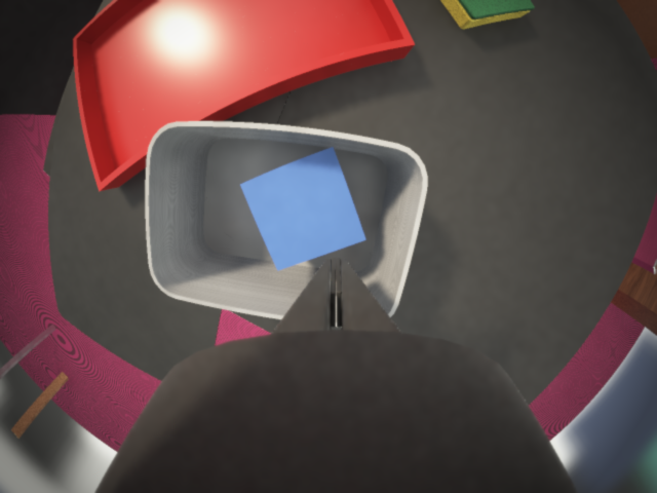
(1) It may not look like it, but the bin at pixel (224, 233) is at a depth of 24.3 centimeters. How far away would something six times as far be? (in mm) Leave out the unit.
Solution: 1458
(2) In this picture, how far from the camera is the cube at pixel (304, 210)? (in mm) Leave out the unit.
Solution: 170
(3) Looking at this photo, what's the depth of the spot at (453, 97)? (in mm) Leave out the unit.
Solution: 207
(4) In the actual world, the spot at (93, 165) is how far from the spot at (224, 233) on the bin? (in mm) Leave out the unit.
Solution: 172
